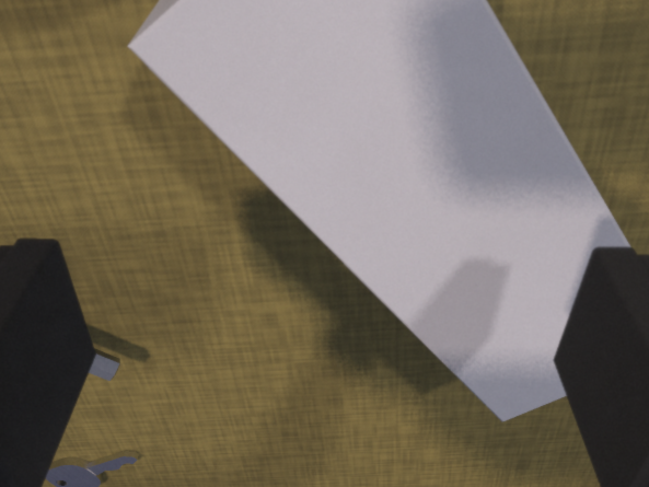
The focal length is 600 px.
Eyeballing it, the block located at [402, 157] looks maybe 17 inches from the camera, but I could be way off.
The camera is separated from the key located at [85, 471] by 8.9 inches.
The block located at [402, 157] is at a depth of 4.2 inches.
